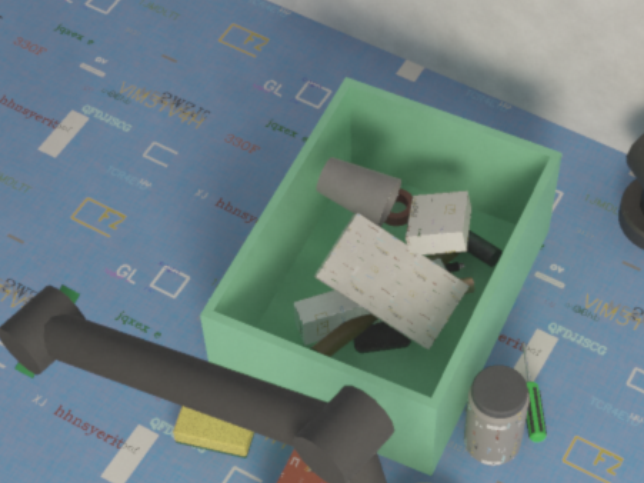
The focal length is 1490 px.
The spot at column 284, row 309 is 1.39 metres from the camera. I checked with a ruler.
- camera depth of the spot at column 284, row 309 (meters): 1.39
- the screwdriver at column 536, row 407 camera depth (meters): 1.31
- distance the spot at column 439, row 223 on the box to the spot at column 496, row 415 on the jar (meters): 0.19
